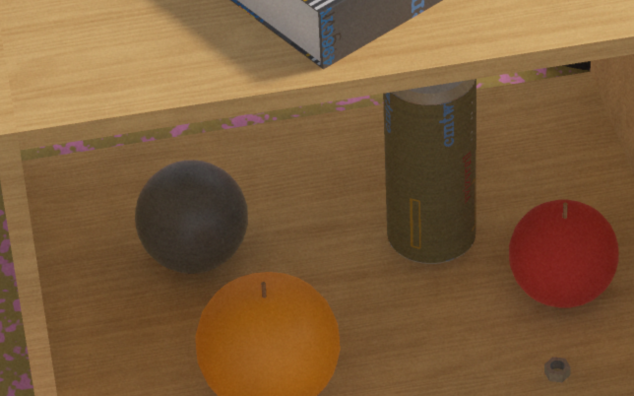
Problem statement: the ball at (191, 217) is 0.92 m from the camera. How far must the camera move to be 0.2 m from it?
0.72 m
